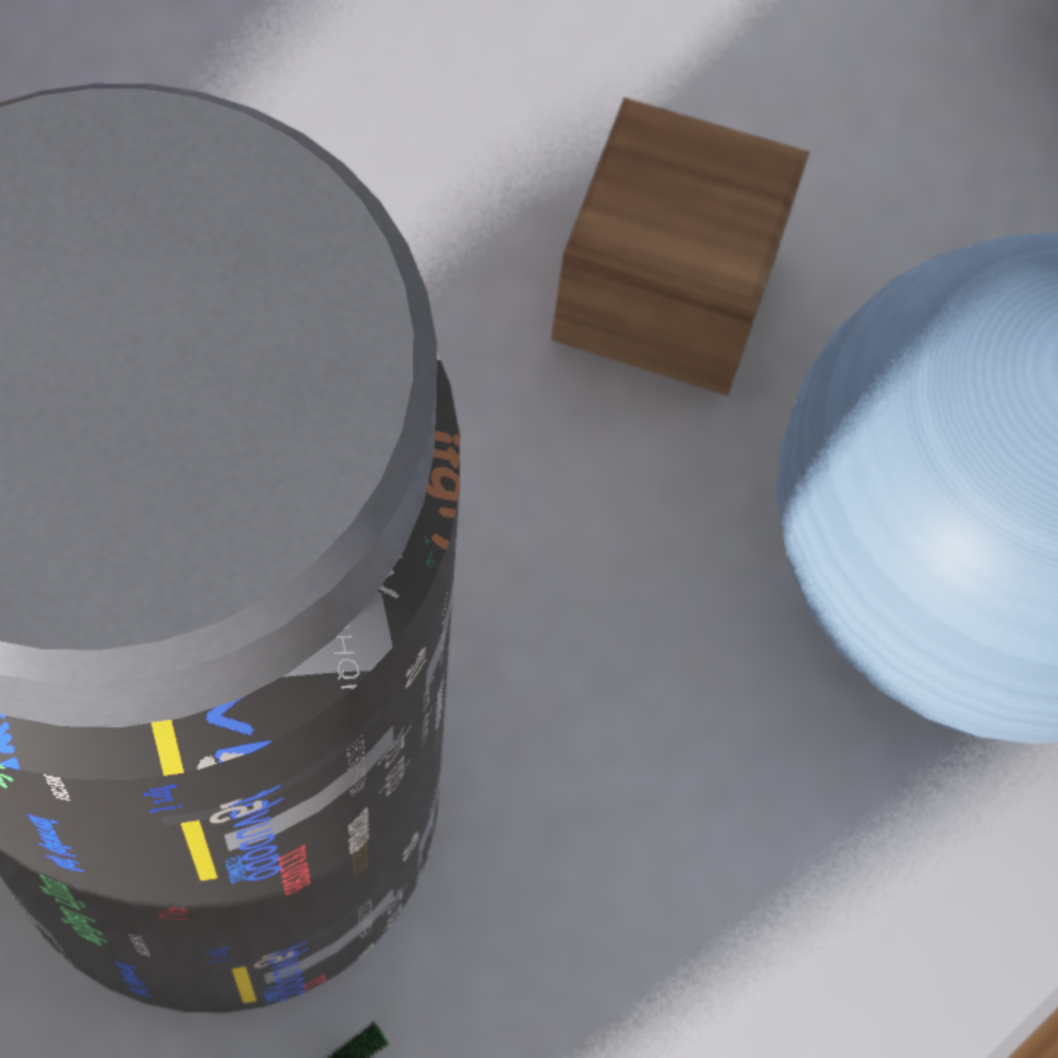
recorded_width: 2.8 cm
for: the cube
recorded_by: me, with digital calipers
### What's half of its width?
1.4 cm

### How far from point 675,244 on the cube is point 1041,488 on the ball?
7.2 cm

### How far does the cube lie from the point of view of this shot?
29.2 cm

